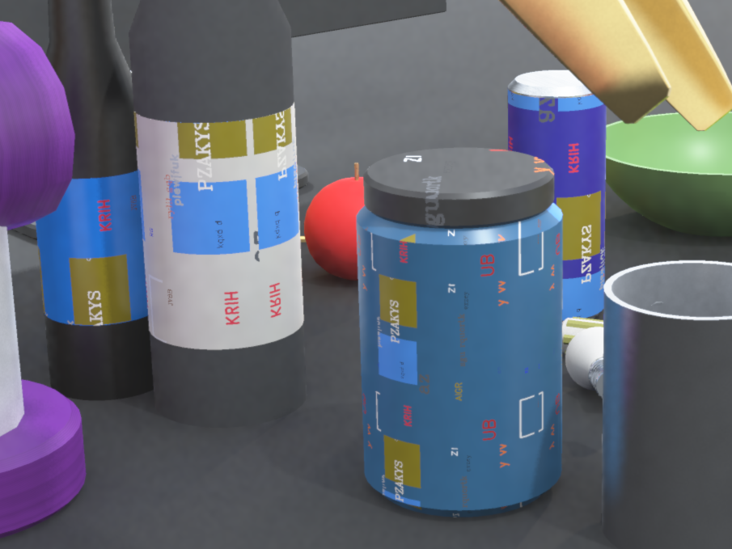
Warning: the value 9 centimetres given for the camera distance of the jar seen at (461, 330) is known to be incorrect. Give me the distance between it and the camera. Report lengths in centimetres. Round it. 75 centimetres
